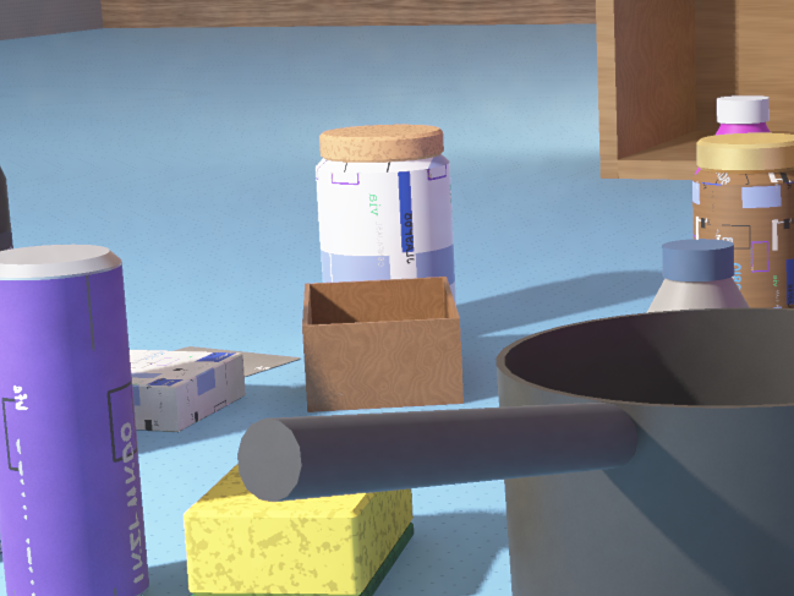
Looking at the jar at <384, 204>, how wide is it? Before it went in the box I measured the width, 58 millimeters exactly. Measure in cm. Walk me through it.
Physical size ≈ 5.8 cm, as given
There's nothing to calculate: the width is 5.8 cm.
